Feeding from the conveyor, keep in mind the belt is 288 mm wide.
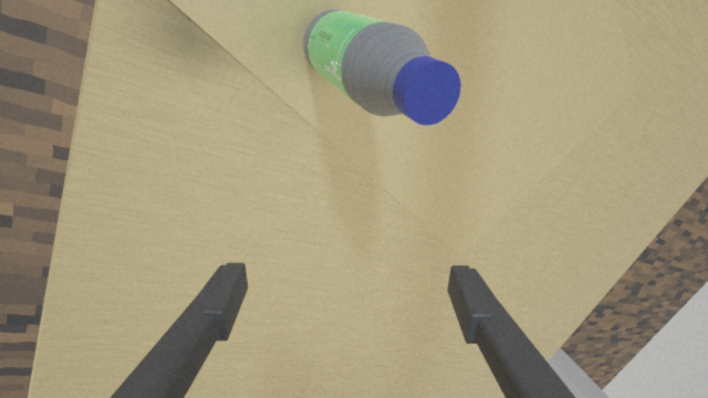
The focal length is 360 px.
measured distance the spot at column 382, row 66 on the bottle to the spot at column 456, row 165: 240 mm
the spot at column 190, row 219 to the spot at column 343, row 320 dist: 237 mm
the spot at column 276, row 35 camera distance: 271 mm
